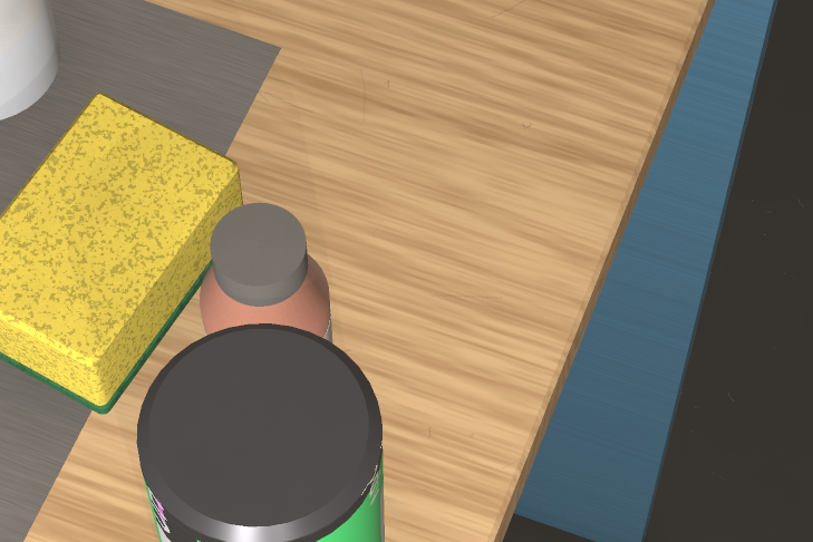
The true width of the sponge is 0.07 metres.
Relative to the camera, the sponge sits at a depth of 0.78 metres.
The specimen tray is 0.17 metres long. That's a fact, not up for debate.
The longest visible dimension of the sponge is 0.1 metres.
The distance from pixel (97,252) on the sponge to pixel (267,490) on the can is 0.15 metres.
